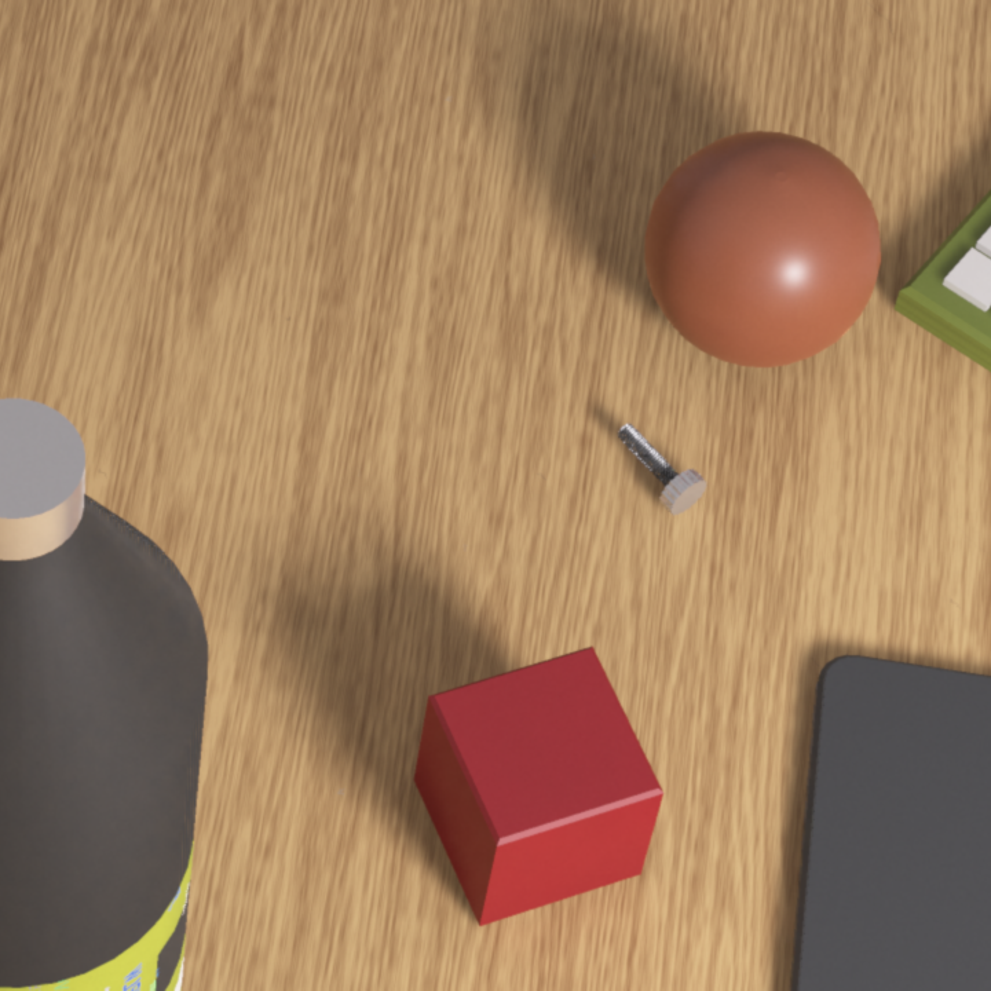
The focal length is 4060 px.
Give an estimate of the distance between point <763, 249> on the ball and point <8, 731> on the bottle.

40 centimetres

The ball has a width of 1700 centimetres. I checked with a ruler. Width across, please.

About 7 centimetres, going by the photo. Is 1700 centimetres a typo?

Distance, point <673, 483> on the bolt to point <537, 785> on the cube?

13.9 centimetres

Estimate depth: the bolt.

121.4 centimetres

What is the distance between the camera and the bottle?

86.9 centimetres

